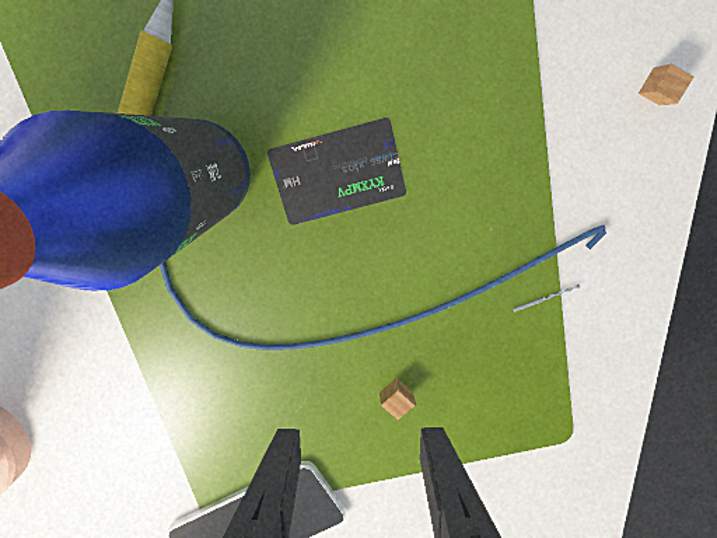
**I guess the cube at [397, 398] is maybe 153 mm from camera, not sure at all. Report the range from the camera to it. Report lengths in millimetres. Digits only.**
340

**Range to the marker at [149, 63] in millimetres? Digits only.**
267

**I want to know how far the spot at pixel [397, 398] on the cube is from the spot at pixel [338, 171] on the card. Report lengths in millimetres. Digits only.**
175

